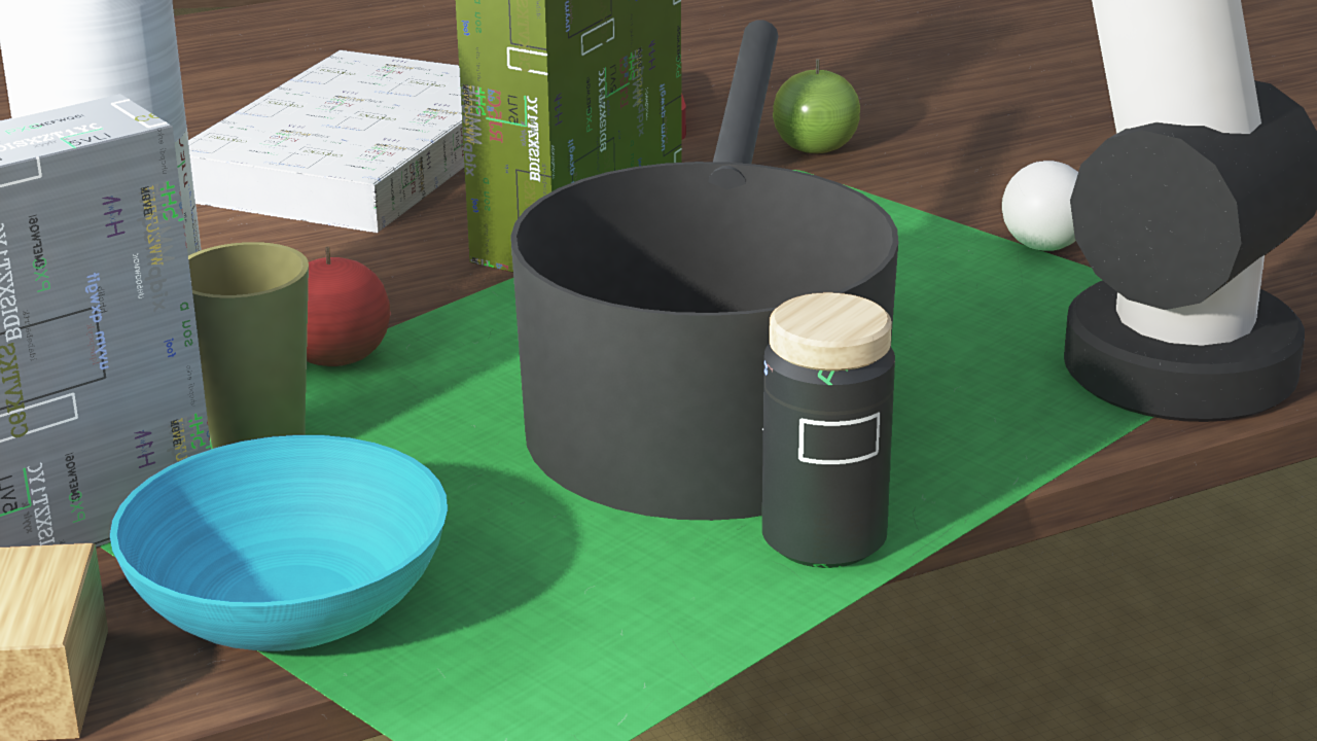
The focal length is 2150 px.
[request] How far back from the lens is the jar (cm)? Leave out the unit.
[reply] 99.4
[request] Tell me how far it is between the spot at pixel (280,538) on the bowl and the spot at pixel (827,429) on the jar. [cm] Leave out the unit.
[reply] 27.3
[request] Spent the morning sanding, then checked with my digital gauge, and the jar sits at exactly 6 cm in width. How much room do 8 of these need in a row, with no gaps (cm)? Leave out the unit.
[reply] 48
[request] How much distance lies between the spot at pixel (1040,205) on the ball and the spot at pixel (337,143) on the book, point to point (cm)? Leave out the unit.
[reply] 47.5
